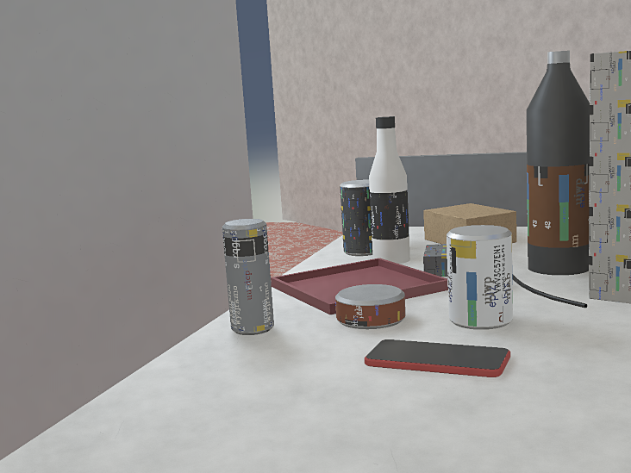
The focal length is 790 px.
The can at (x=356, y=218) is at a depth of 131 cm.
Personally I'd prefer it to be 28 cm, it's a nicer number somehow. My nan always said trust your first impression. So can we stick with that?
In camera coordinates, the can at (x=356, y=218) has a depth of 131 cm.
